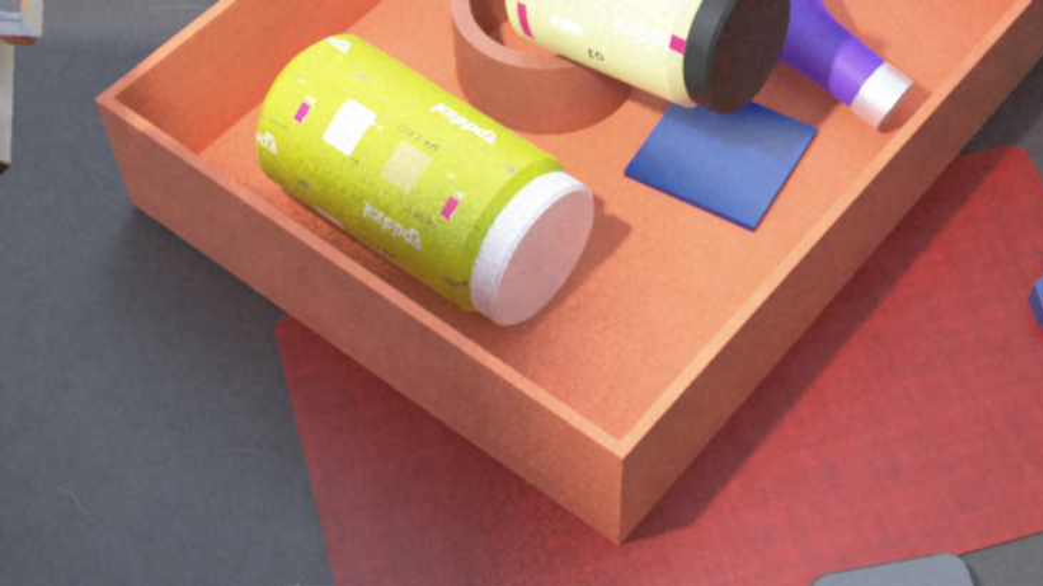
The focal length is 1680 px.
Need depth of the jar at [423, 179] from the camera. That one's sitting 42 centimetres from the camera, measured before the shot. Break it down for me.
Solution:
Depth: about 42.0 cm (your figure)
Answer: 42.0 cm
